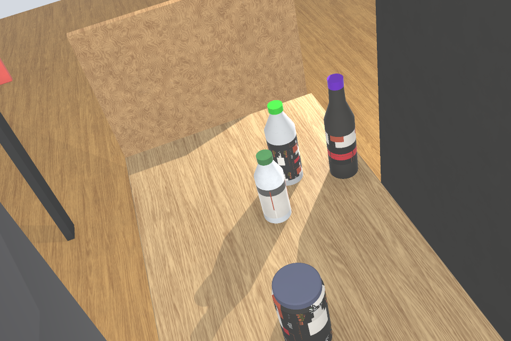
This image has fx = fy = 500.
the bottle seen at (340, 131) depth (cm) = 97
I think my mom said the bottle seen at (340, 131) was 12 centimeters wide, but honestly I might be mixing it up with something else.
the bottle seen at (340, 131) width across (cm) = 6
